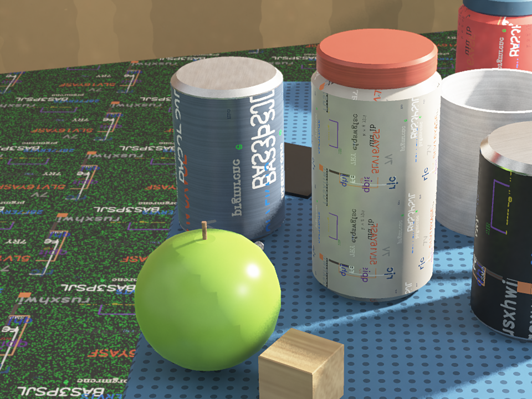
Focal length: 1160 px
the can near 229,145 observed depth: 74 cm
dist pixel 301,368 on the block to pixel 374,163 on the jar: 14 cm
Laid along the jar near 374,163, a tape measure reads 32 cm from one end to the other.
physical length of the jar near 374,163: 32 cm
